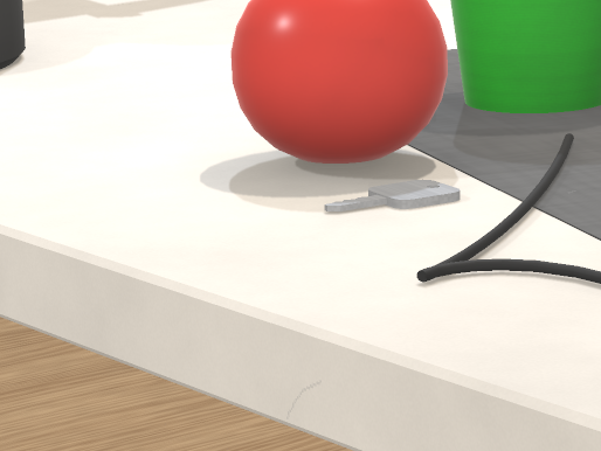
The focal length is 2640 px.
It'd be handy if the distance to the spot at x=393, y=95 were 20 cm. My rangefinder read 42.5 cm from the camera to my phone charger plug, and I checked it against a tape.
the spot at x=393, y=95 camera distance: 82.7 cm
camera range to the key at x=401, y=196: 79.5 cm
